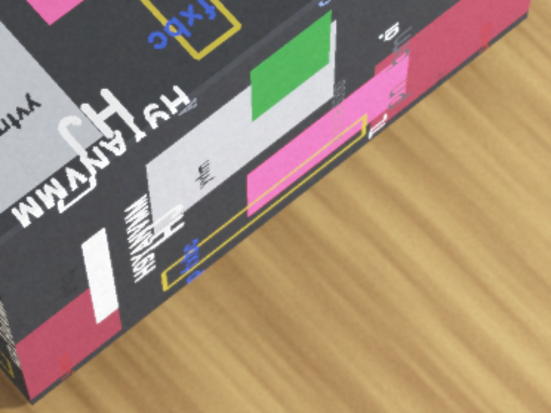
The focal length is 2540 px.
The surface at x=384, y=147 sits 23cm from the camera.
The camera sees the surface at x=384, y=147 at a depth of 23cm.
